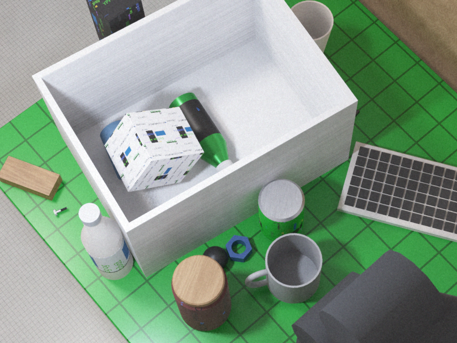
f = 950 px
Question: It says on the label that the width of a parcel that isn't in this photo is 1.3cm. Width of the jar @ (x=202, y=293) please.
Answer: About 8cm.

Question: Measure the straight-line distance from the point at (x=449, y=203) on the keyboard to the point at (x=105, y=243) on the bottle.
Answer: It comes to 58cm.

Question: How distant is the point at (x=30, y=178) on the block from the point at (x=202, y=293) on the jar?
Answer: That's roughly 41cm.

